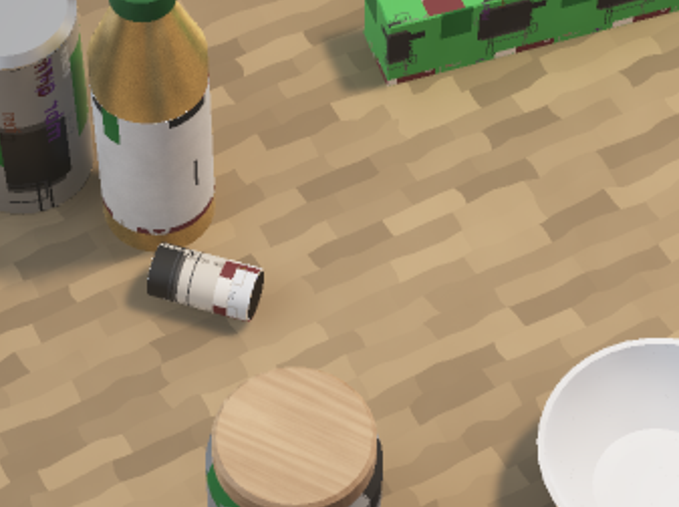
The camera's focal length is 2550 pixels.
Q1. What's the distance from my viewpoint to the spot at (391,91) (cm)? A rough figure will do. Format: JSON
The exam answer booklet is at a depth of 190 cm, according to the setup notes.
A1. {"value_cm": 128}

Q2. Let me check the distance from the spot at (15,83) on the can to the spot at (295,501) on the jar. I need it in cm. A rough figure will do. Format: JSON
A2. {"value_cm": 25}

